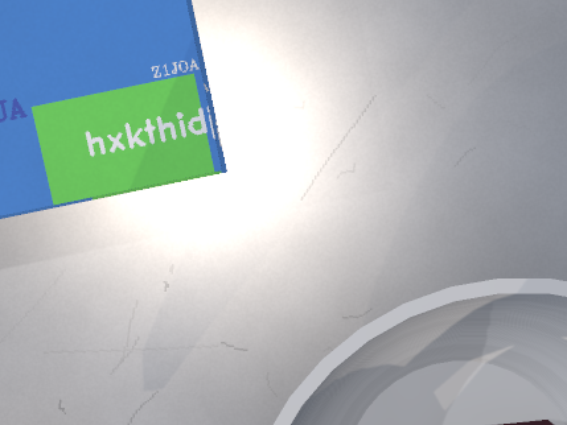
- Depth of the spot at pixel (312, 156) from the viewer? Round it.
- Maybe 15 cm.
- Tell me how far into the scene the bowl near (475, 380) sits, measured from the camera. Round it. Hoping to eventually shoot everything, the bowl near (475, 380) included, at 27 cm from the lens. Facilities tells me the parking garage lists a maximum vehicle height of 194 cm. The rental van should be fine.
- Looks like 15 cm.
